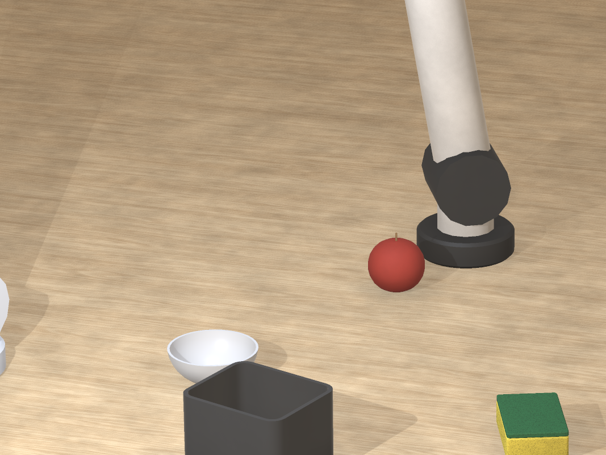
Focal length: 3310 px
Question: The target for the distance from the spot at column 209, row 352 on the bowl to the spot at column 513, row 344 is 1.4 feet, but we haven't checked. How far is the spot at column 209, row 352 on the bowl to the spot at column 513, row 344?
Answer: approx. 1.2 feet

